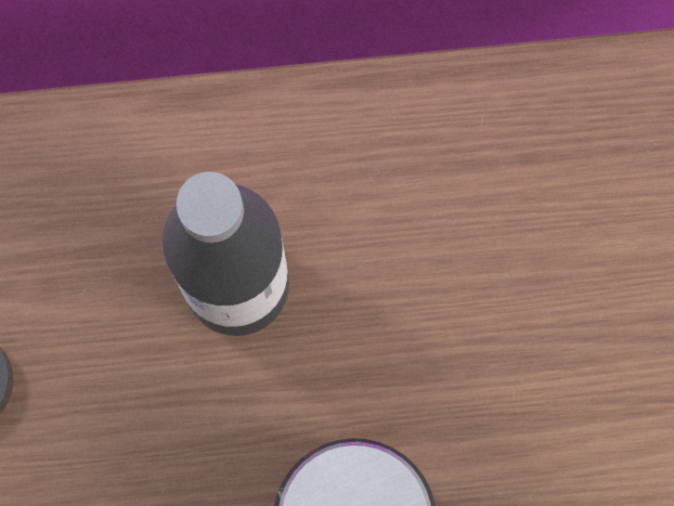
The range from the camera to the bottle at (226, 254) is 0.95 m.
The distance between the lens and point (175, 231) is 0.97 m.
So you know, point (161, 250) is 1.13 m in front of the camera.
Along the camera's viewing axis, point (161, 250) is 1.13 m out.
